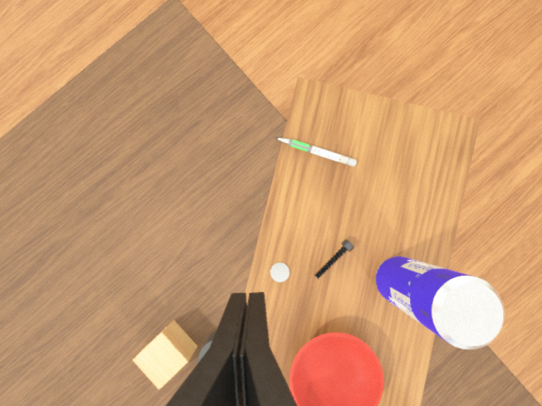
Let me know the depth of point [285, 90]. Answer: Depth: 110.9 centimetres.
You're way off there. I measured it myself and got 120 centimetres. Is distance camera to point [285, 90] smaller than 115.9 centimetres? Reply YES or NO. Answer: NO
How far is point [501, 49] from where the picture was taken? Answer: 120.5 centimetres.
